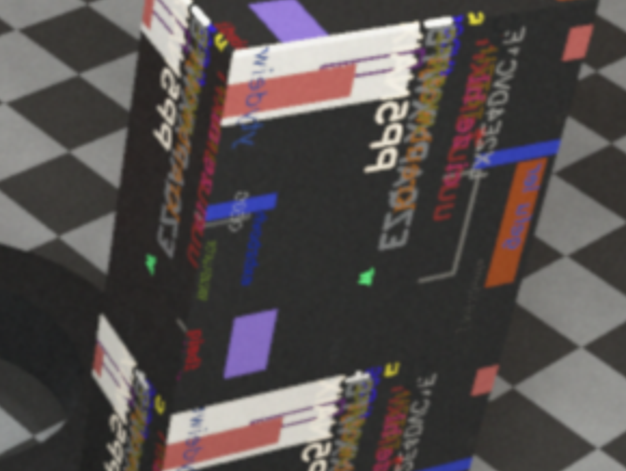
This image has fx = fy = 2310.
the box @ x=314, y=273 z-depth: 49.2 cm
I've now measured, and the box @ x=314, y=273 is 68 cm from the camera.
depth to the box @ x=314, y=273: 68 cm
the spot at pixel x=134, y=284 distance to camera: 69.4 cm
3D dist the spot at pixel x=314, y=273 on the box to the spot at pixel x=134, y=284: 5.6 cm
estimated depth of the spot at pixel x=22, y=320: 86.9 cm
